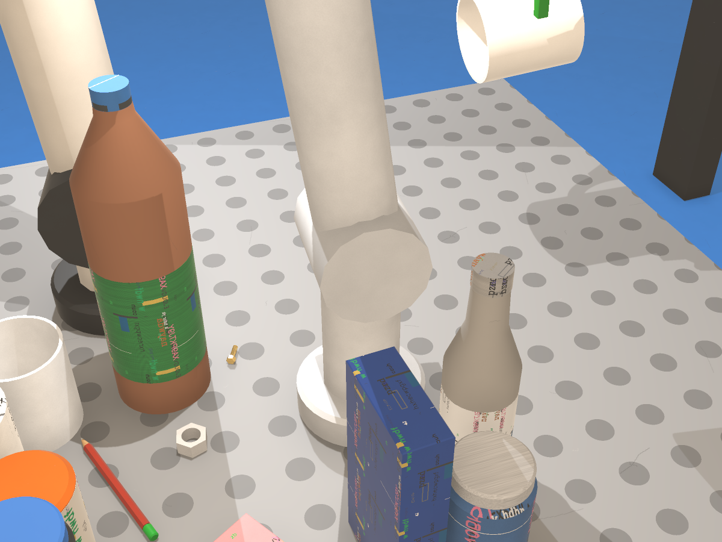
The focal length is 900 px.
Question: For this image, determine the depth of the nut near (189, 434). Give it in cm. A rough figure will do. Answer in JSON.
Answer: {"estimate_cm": 80}

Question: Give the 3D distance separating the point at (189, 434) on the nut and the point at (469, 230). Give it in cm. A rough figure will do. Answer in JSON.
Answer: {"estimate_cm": 43}

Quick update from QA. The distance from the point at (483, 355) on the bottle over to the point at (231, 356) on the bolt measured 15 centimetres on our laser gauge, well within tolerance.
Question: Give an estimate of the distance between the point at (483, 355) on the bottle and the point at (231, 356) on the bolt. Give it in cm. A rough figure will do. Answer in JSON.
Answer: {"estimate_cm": 15}

